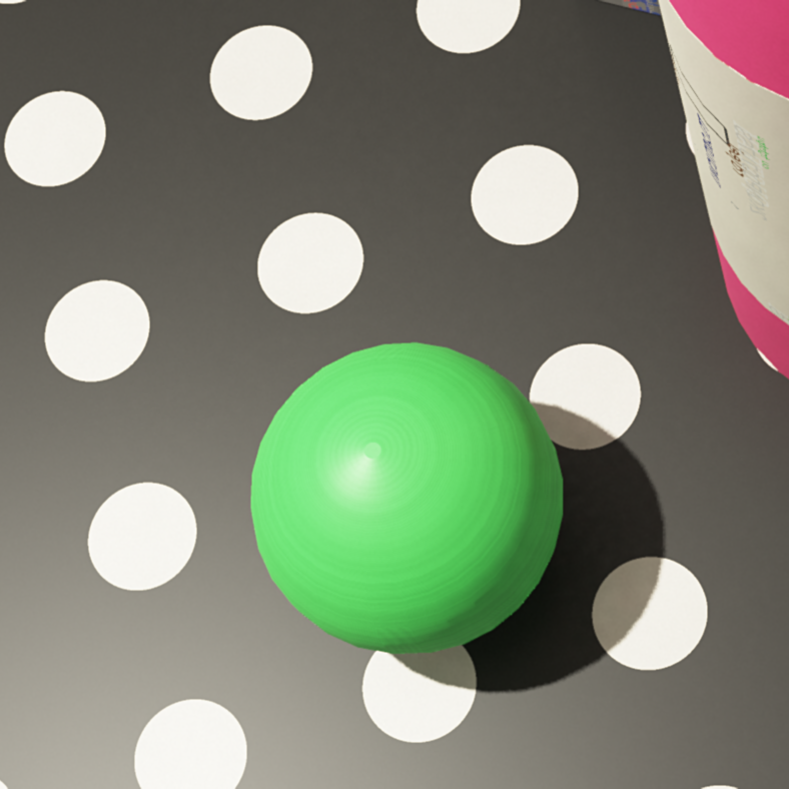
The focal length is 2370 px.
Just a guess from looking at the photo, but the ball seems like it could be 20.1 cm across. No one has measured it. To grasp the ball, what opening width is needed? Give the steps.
Depth ≈ 49.6 cm
Opposite edges: (251, 498), (562, 498)
Size in pixels = 562 - 251 = 311 px
Actual size = depth · size in pixels / focal length = 49.6 · 311 / 2370 = 6.5 cm
